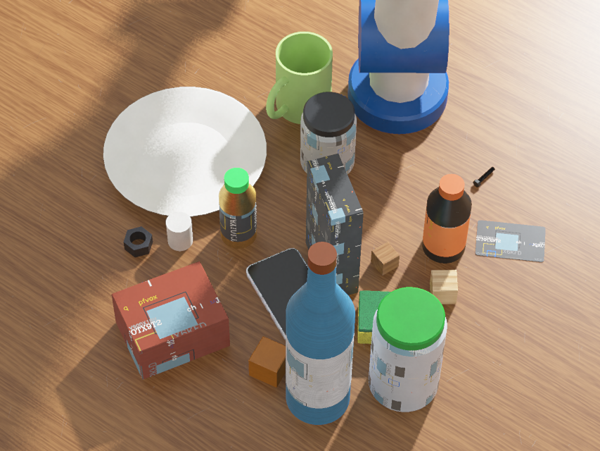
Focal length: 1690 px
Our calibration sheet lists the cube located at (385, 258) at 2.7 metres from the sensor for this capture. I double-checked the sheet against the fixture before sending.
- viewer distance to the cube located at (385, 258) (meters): 2.7
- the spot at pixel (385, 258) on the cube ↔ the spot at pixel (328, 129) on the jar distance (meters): 0.2
